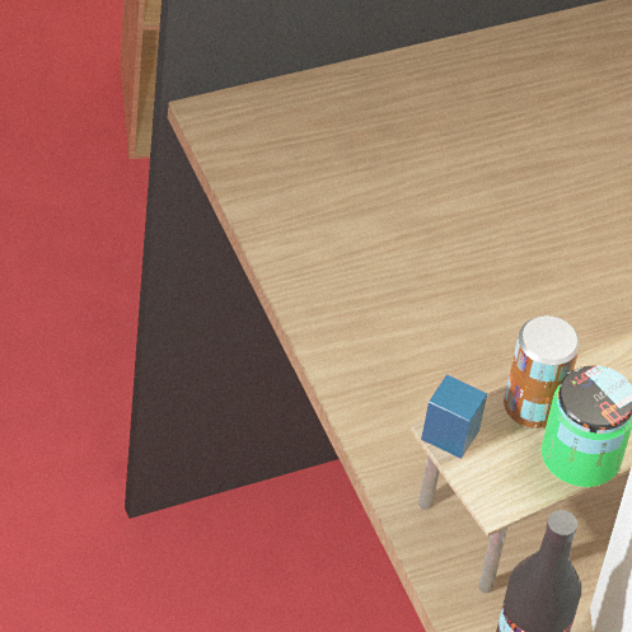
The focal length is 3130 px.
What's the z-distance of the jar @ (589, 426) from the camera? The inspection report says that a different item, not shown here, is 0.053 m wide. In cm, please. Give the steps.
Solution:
True span ≈ 8.6 cm
Endpoints: (550, 414), (628, 437)
Span in pixels = √((628 − 550)² + (437 − 414)²) = 81 px
Depth = focal length × true span ÷ span in pixels = 3130 × 8.6 ÷ 81 = 332.3 cm
